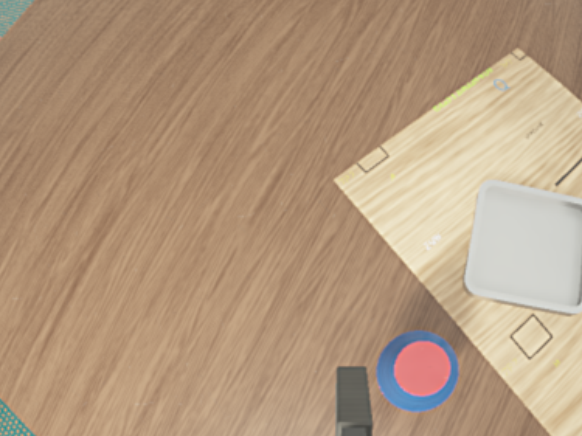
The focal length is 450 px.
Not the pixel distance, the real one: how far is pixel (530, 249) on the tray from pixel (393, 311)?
129 millimeters
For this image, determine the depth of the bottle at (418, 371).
229 millimeters
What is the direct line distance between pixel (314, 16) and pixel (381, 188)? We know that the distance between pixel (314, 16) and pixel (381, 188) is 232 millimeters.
232 millimeters
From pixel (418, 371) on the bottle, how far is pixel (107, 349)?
286 millimeters
